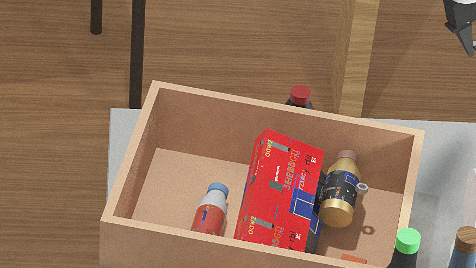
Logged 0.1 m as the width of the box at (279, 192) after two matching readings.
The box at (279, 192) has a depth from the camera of 2.35 m.
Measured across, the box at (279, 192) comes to 0.1 m.
